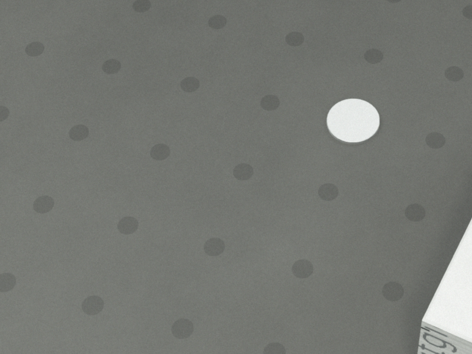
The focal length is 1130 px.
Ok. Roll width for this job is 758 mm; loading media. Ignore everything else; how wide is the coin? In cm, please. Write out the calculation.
Distance ≈ 46.2 cm
Opposite edges: (326, 121), (379, 121)
Size in pixels = 379 - 326 = 53 px
True size = distance × size in pixels / focal length = 46.2 × 53 / 1130 = 2.2 cm
